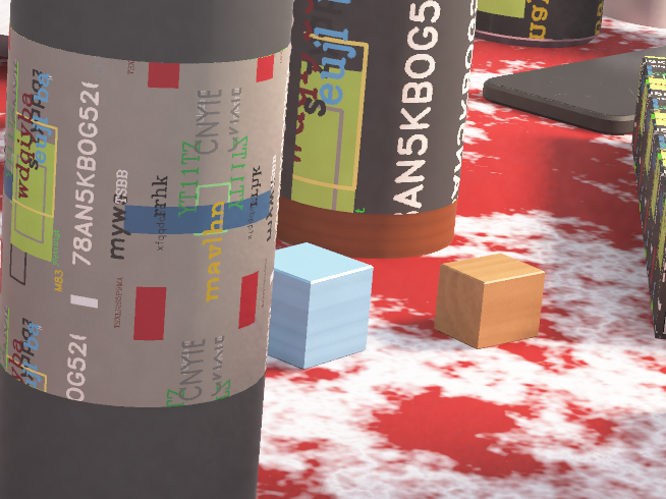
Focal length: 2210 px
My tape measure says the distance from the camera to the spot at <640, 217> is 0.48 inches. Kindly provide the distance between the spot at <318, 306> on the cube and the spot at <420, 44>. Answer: ~4.7 inches
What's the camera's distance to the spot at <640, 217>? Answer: It looks closer to 30.7 inches, so I'd double-check that 0.48 inches.
